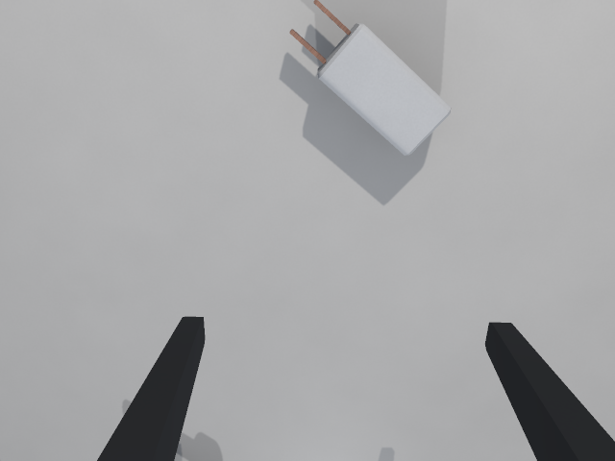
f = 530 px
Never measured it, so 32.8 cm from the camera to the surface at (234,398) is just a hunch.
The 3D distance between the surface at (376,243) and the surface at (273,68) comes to 8.4 cm.
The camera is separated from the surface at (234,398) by 26.3 cm.
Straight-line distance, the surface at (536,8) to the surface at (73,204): 19.6 cm.
